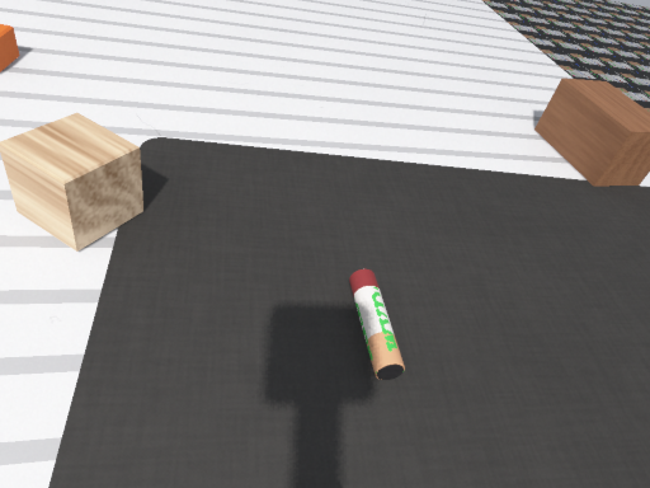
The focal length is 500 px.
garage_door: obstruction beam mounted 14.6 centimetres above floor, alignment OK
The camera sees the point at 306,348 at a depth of 17.6 centimetres.
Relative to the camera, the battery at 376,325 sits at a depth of 17.7 centimetres.
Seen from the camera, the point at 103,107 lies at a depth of 26.4 centimetres.
